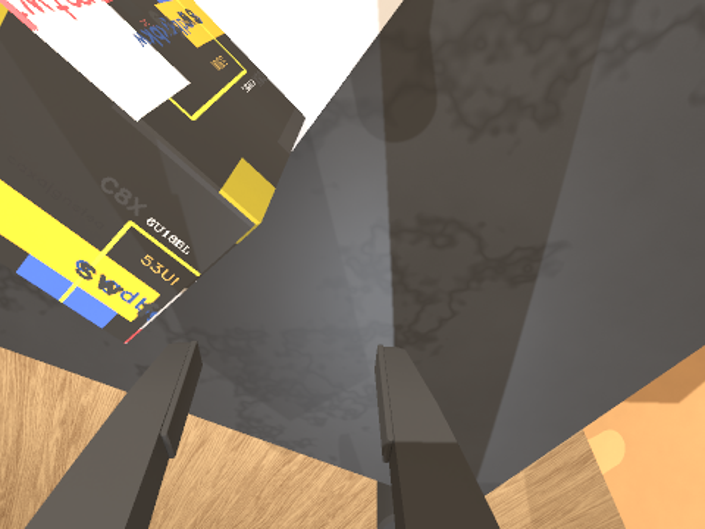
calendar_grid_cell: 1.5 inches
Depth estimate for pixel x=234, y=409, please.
12.2 inches.
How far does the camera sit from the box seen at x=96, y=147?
The depth is 4.1 inches.
